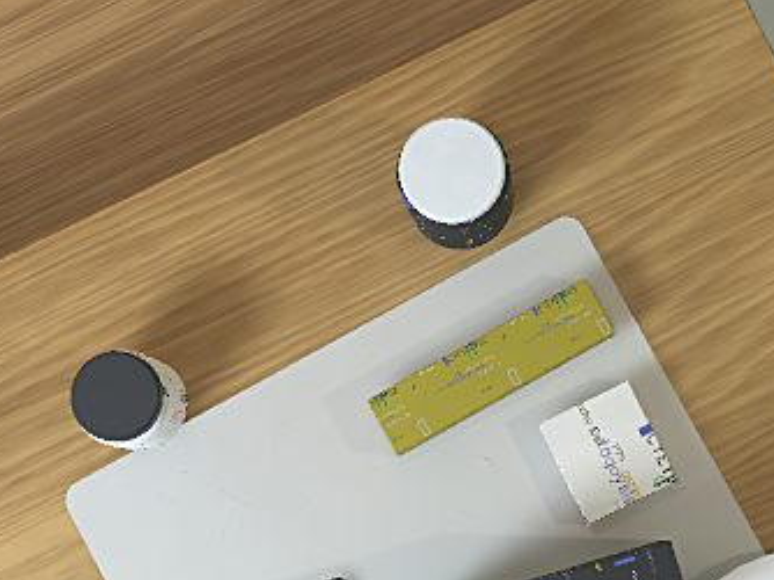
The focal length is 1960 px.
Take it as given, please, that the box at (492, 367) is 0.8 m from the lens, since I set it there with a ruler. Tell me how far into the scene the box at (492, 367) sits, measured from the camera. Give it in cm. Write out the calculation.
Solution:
Distance from the camera = 80.0 cm (your figure)
Answer: 80.0 cm
